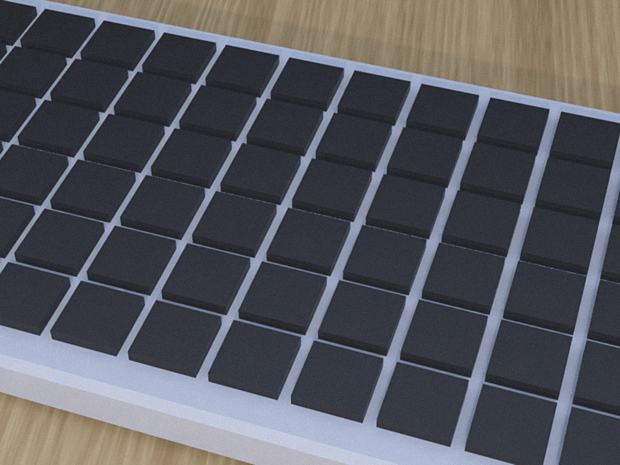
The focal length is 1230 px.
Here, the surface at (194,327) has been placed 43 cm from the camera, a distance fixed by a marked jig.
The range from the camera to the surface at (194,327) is 43 cm.
